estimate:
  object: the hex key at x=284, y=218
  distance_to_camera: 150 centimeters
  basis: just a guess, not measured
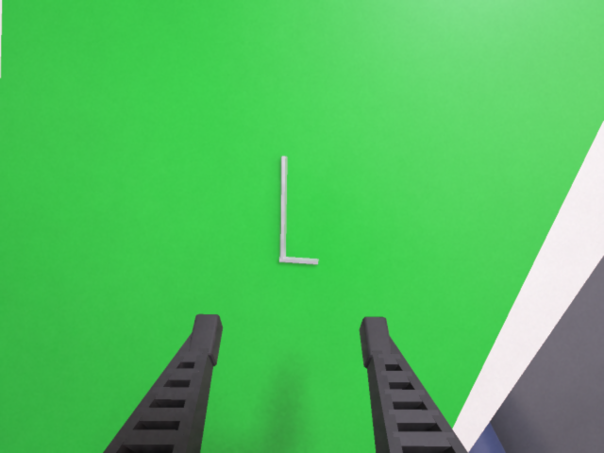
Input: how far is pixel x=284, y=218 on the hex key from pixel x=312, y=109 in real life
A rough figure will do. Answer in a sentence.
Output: The distance is about 6 centimeters.
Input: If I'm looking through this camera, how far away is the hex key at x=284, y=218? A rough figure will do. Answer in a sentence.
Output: It's 20 centimeters away.
